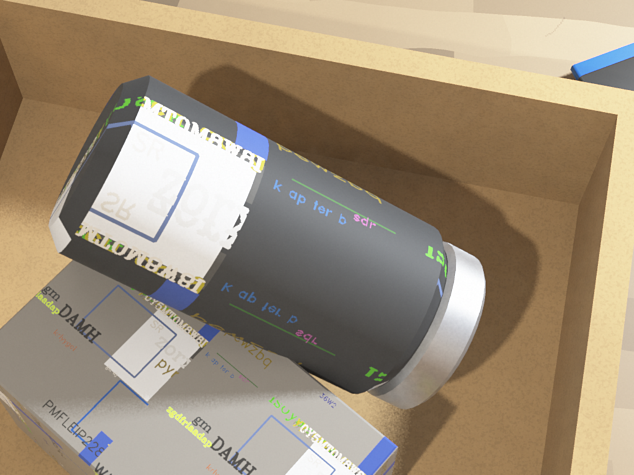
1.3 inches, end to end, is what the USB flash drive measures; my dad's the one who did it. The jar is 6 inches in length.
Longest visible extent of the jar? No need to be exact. 6 inches.
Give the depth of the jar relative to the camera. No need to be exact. Approx. 17 inches.
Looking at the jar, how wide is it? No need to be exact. Approx. 3 inches.
